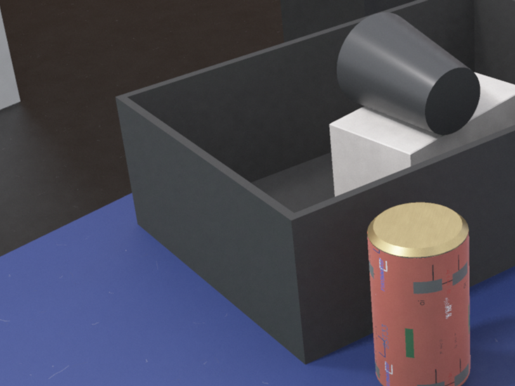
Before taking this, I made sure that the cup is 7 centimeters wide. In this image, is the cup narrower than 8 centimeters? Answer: Yes
